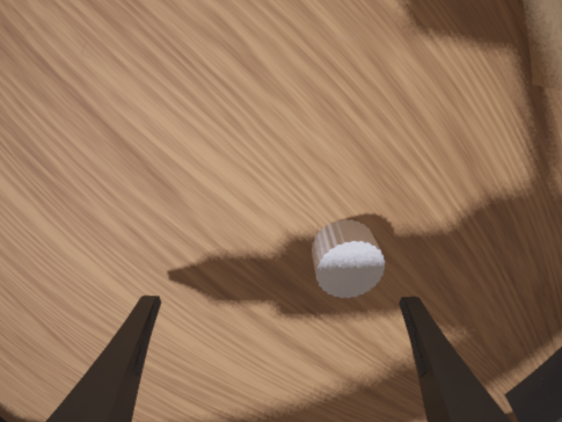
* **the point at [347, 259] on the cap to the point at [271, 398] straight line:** 4.5 inches
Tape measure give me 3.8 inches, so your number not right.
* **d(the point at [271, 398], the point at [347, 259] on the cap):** 3.8 inches
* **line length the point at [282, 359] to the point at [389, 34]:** 5 inches
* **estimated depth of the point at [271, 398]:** 5.7 inches
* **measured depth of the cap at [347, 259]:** 3.6 inches
